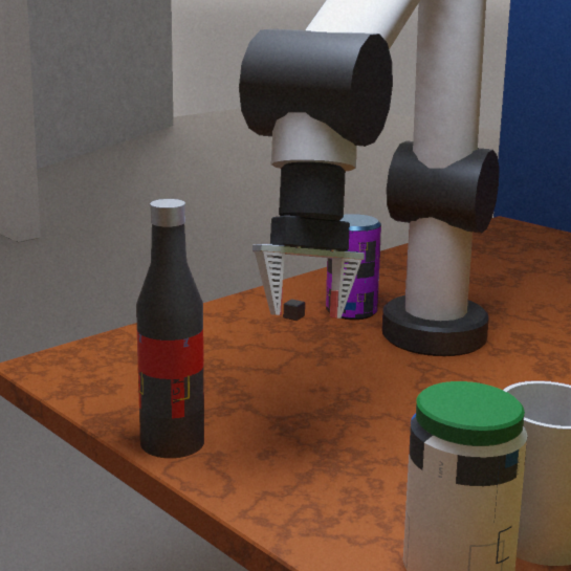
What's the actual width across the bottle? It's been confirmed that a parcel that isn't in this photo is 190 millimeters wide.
around 58 millimeters

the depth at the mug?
around 688 millimeters

